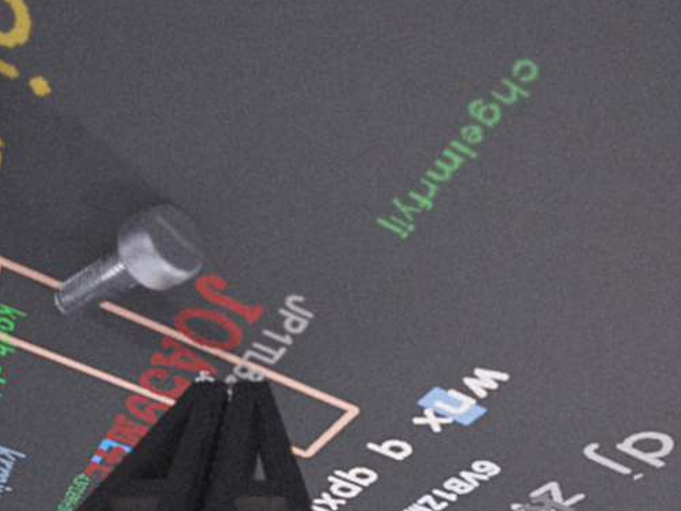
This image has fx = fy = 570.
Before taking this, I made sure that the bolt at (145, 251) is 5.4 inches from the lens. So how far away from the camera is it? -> 5.4 inches
